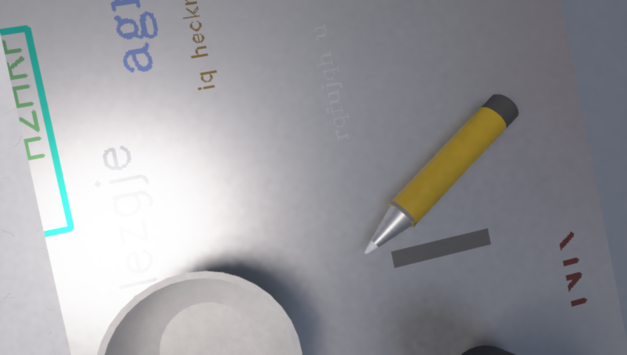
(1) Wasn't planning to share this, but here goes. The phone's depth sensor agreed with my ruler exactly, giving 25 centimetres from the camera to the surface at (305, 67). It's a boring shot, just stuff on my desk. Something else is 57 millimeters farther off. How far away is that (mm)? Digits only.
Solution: 307
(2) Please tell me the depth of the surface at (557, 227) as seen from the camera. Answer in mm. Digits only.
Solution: 271
